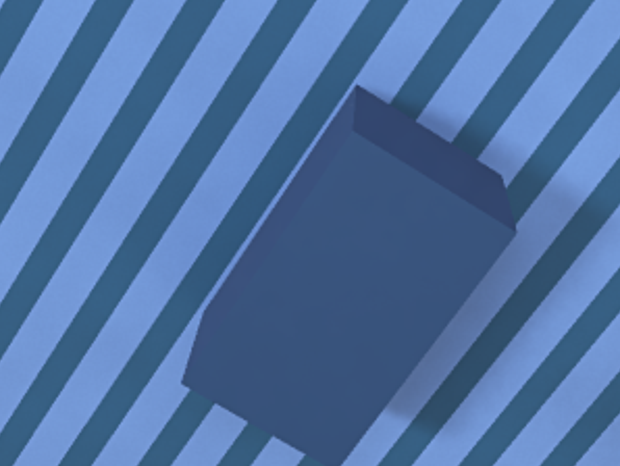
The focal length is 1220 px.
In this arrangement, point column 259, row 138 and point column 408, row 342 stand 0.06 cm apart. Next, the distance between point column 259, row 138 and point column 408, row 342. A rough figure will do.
That 0.06 cm doesn't fit this picture. I'd estimate 0.06 m.
